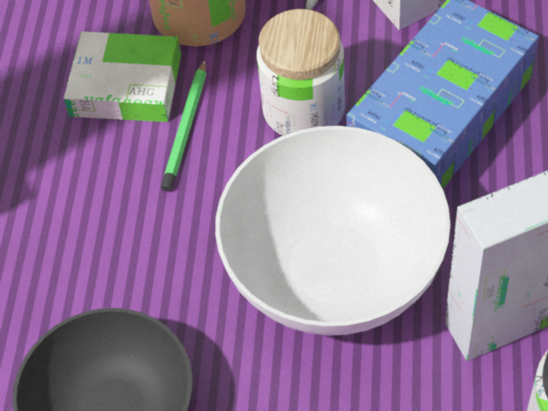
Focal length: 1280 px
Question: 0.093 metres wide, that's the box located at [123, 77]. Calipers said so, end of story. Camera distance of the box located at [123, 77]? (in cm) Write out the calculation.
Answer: Actual size ~ 9.3 cm (given)
Edge pixels: (70, 73), (175, 79)
Apparent size = sqrt((175 - 70)**2 + (79 - 73)**2) = 105 px
Depth = focal length * actual size / apparent size = 1280 * 9.3 / 105 = 113.4 cm
